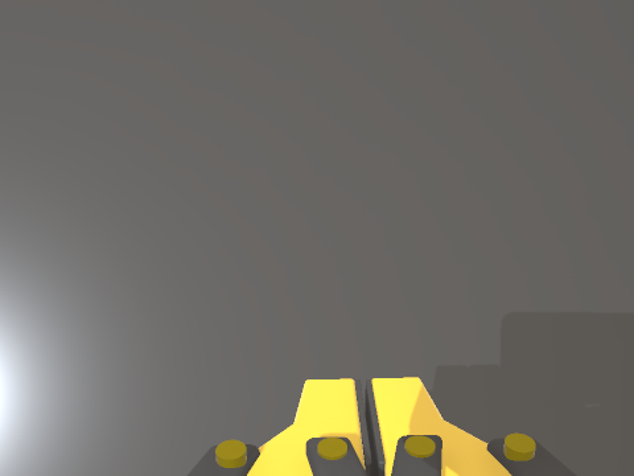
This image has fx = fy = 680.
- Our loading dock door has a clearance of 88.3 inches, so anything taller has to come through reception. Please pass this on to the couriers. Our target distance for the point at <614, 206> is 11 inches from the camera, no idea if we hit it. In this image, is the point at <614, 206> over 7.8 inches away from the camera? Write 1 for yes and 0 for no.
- 1
